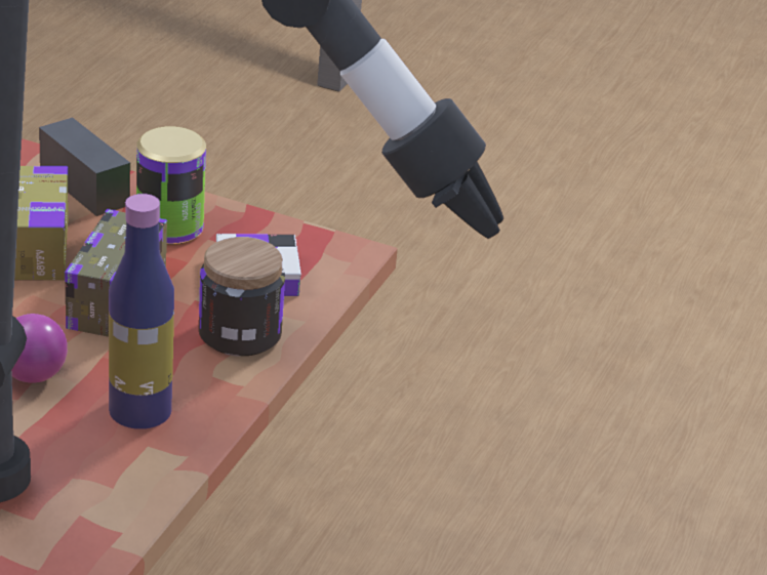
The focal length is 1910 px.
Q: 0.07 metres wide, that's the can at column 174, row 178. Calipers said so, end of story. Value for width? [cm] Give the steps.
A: Actual size = 7.0 cm (your figure)
No estimate is needed, so the answer is 7.0 cm.
